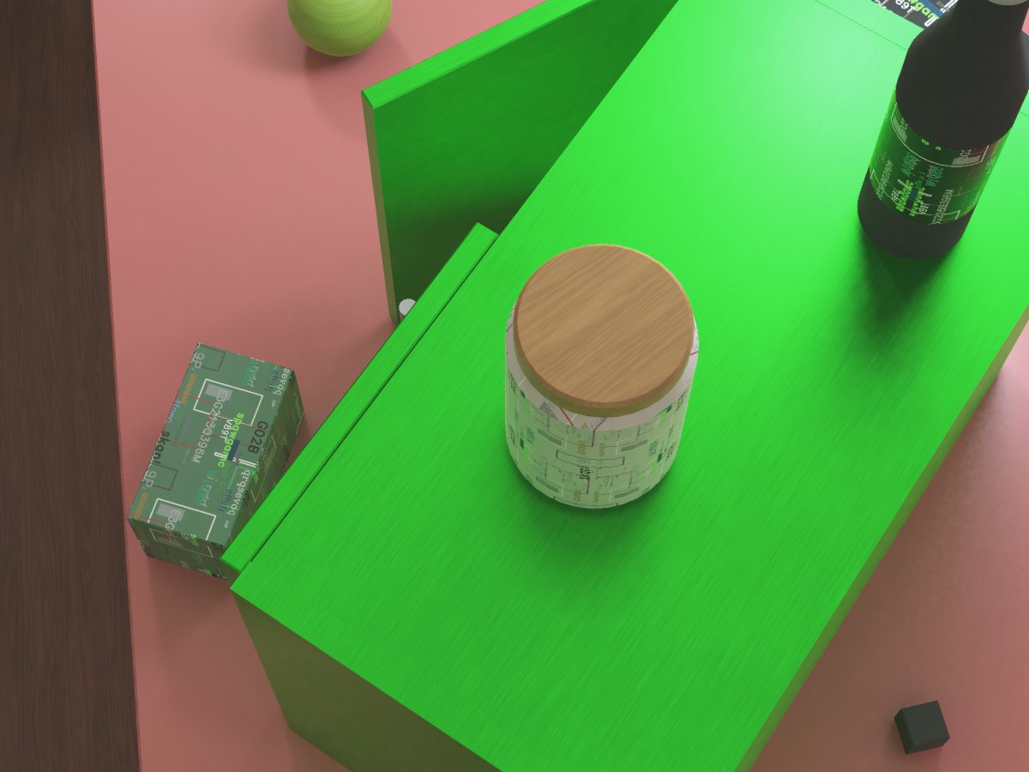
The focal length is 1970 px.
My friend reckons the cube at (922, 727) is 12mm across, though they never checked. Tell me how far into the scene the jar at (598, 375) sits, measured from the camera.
883mm.
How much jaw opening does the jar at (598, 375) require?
86mm.
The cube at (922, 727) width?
28mm.
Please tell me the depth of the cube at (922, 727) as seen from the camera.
1224mm.
